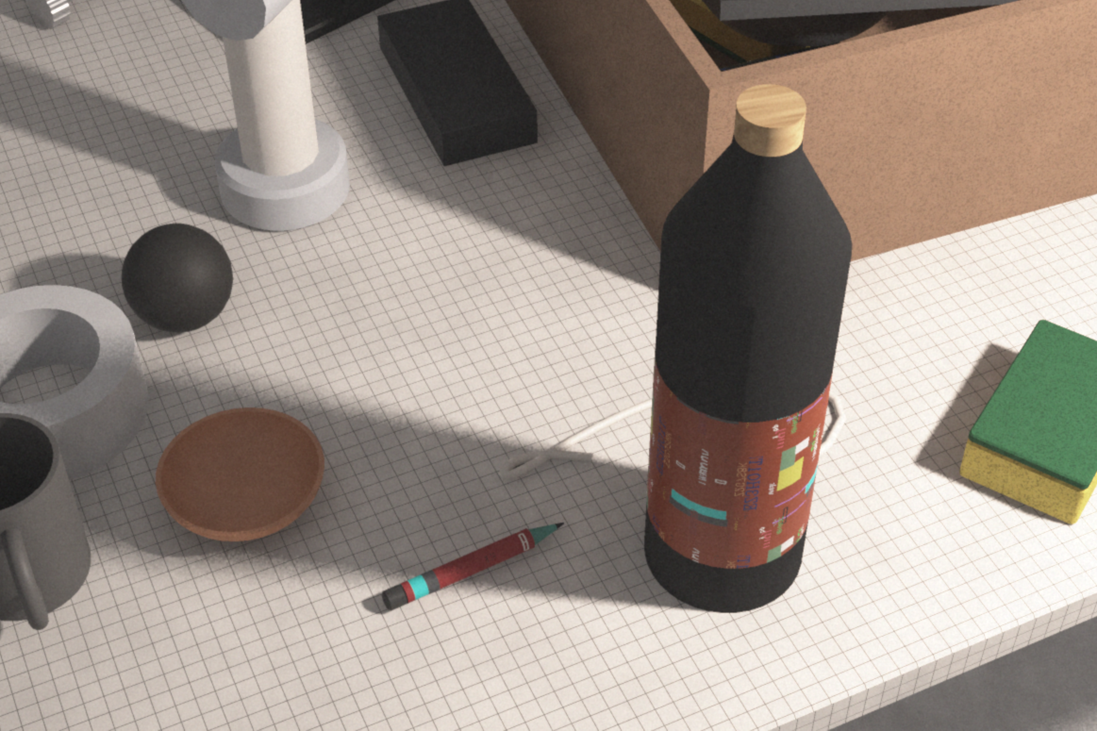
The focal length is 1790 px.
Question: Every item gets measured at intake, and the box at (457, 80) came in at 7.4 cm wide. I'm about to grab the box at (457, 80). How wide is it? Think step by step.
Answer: Actual span = 7.4 cm (from the question)
No estimate is needed, so the answer is 7.4 cm.
